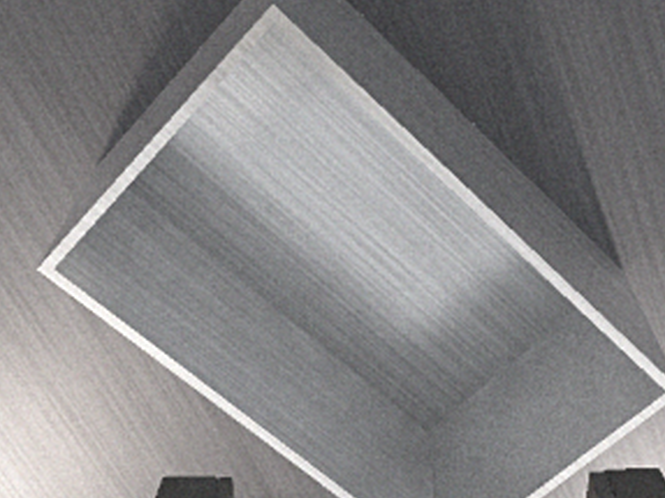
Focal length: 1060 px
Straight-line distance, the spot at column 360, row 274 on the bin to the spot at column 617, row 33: 0.08 m.
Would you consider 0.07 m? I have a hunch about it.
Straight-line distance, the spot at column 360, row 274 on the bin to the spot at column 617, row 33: 0.08 m.
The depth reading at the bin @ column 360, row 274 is 0.27 m.
